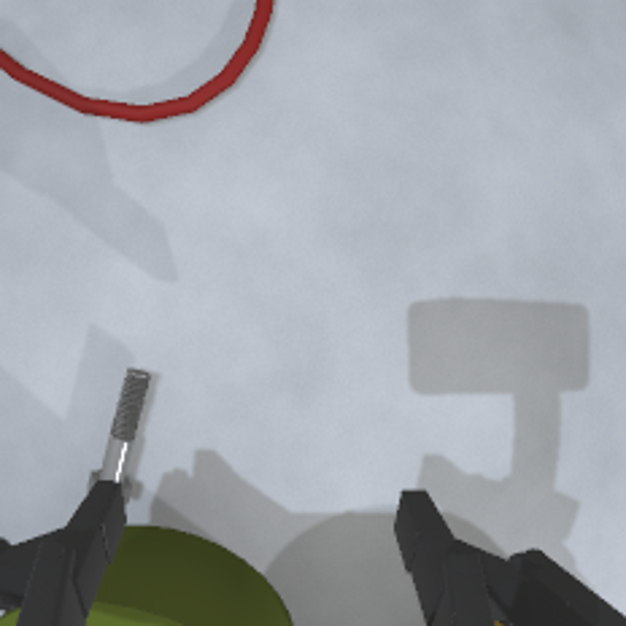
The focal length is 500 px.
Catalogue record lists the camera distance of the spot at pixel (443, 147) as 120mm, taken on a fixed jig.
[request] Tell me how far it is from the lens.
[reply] 120mm.
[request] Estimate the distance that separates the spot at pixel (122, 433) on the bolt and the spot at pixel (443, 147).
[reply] 105mm.
